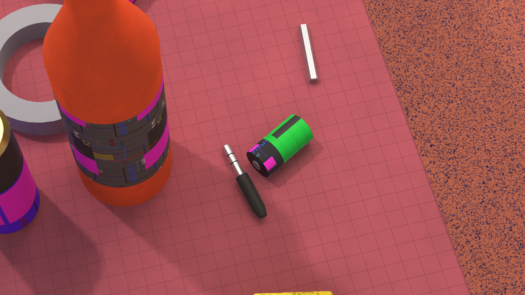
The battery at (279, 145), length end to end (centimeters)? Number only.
5.5
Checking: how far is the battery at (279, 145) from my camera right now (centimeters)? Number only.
79.7
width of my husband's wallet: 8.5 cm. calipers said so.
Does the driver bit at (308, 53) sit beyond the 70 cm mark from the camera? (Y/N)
Y
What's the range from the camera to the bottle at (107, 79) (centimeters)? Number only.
62.7
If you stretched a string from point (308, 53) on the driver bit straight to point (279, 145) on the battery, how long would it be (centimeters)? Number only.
9.9
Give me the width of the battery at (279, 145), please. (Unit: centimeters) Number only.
2.5
